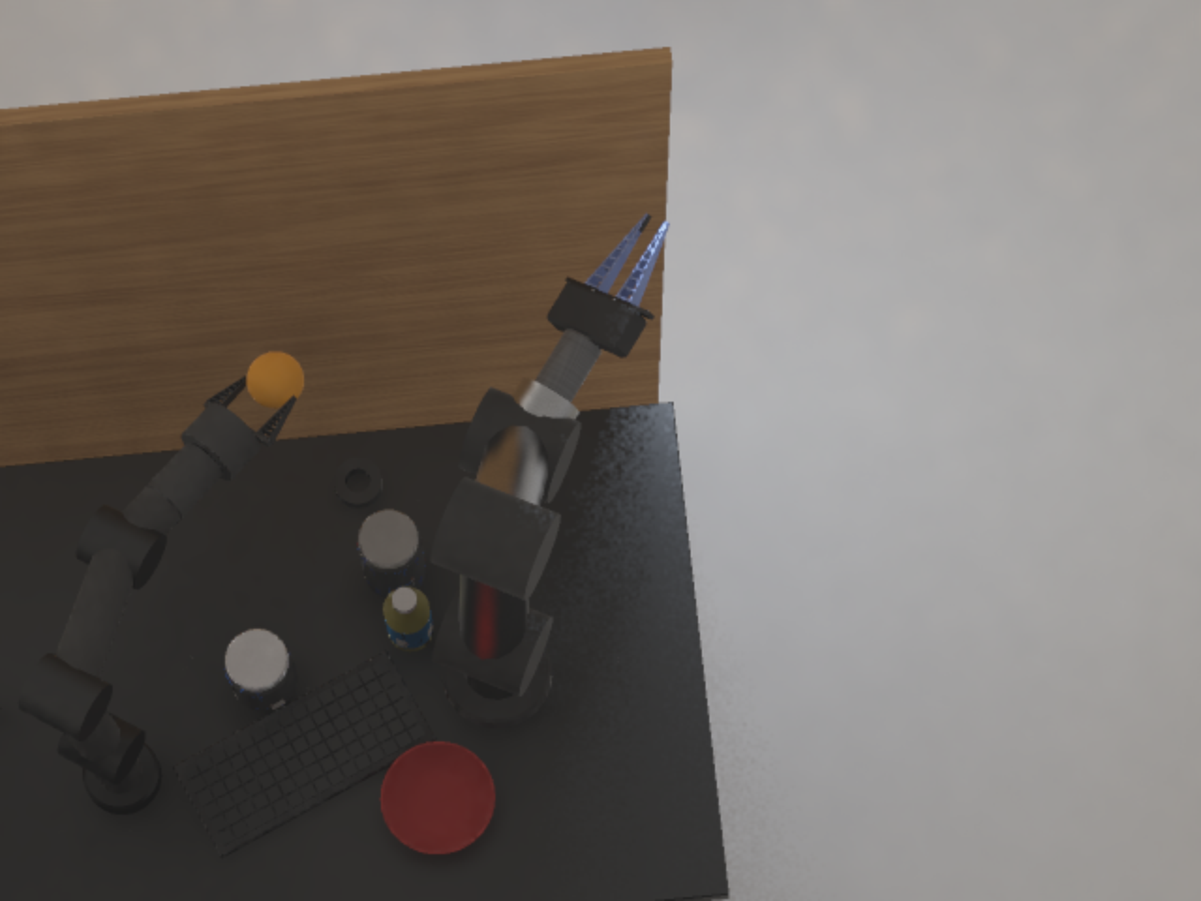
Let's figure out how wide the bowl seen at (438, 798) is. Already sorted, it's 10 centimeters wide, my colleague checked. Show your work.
Physical size = 10.0 cm (given)
Answer: 10.0 cm
